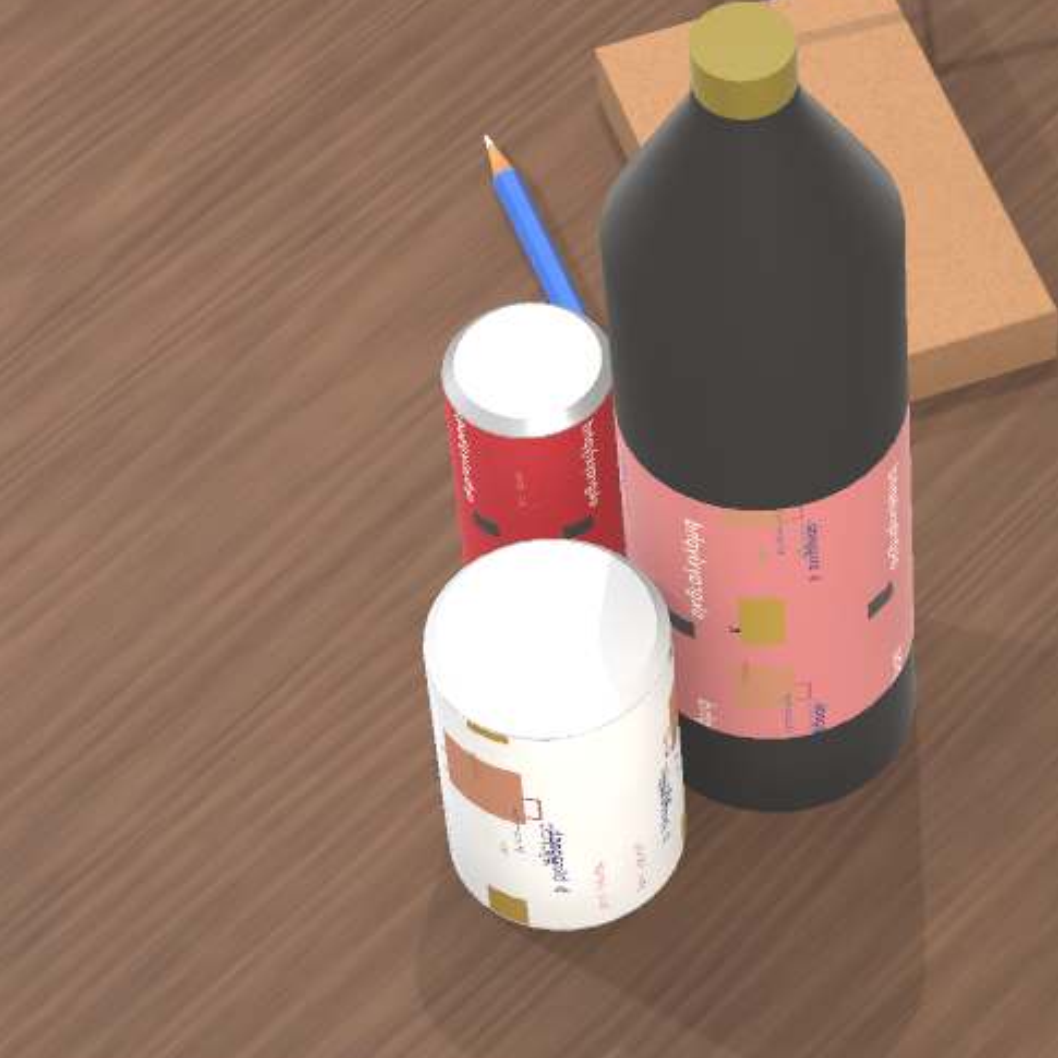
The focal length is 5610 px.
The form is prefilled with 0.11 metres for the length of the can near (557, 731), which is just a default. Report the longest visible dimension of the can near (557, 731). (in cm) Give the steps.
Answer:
Depth: about 170.7 cm
Opposite edges: (539, 539), (571, 928)
Apparent size = sqrt((571 - 539)^2 + (928 - 539)^2) = 390 px
Actual size = depth * apparent size / focal length = 170.7 * 390 / 5610 = 11.9 cm
